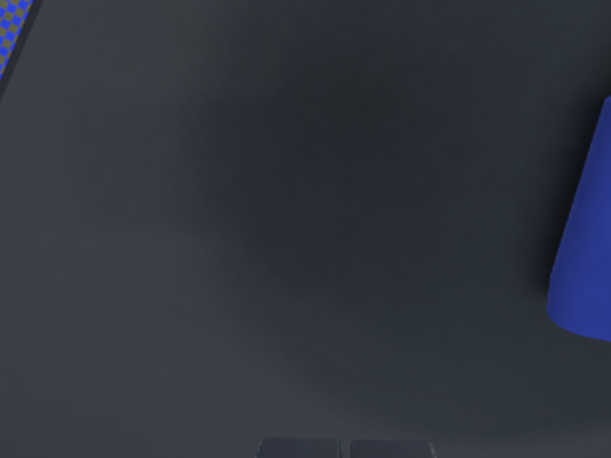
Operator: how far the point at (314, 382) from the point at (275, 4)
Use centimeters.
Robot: 6.5 cm
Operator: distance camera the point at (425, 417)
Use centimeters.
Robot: 14.7 cm
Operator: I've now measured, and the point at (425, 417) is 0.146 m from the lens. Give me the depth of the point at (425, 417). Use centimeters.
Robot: 14.6 cm
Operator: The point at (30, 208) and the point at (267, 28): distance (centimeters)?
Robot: 4.9 cm
